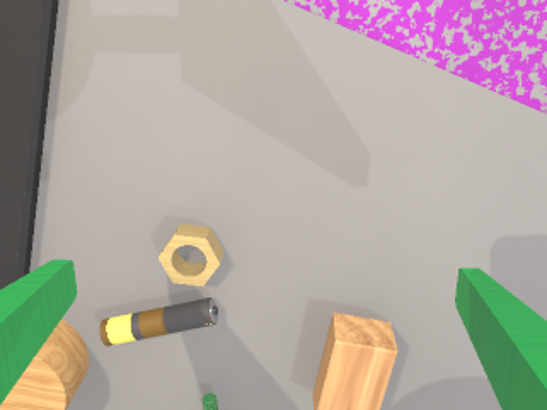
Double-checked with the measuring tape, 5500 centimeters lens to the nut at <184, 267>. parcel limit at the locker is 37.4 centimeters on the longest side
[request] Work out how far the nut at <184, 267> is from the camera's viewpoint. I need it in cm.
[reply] 5500 centimeters can't be right. It looks like about 20.7 centimeters.
